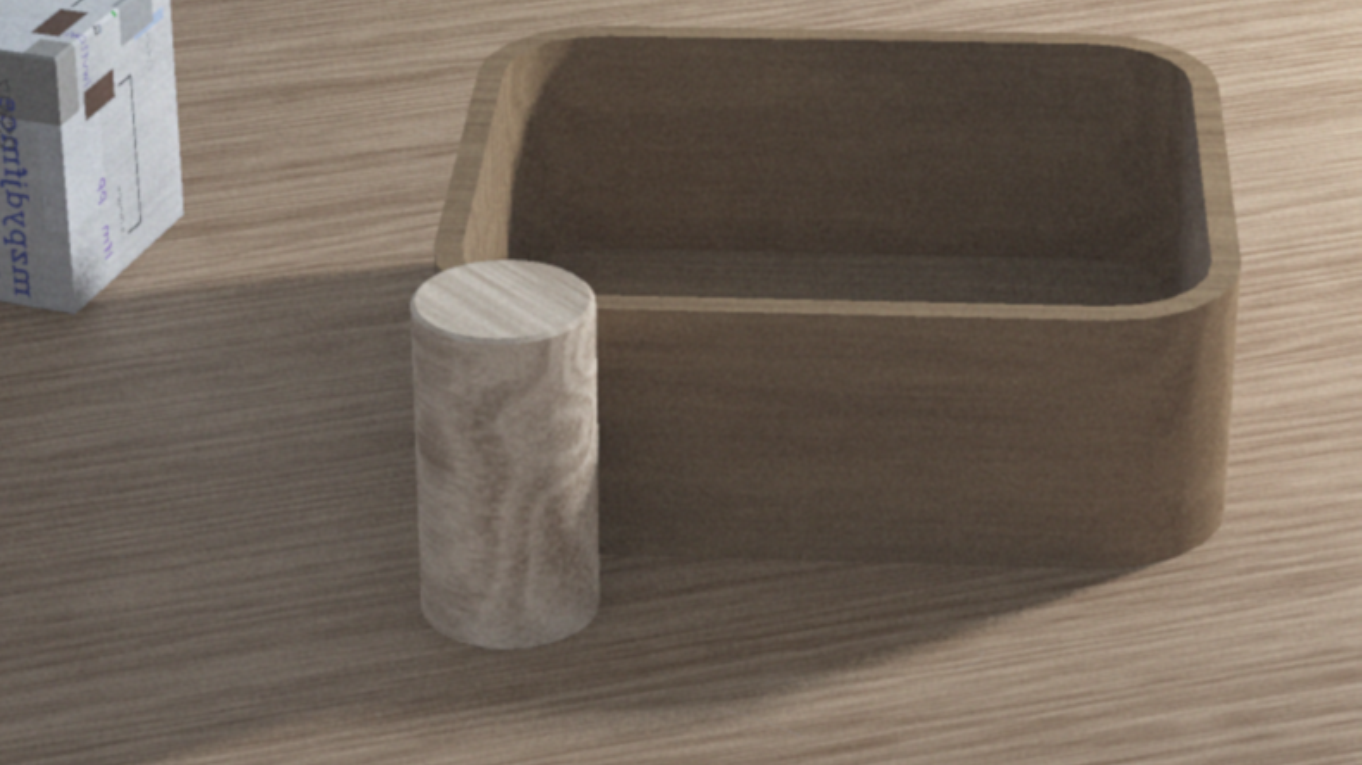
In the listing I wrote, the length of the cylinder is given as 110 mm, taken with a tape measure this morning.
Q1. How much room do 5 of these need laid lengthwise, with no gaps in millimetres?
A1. 550

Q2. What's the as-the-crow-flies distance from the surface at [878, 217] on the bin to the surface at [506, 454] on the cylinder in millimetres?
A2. 280

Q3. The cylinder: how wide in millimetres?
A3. 50

